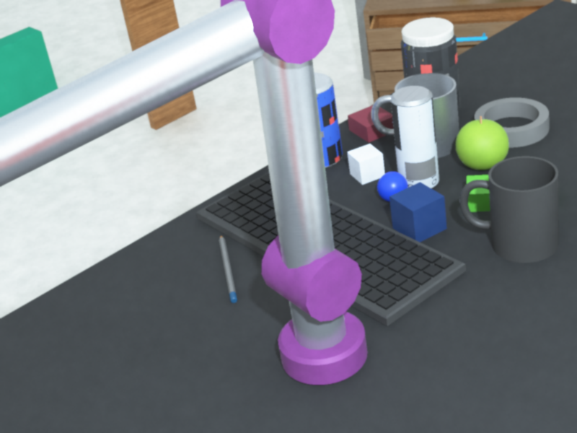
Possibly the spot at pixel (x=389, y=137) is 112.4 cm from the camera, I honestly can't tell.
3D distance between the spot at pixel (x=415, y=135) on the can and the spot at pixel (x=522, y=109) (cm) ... 25.1
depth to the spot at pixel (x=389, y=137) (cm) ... 151.5
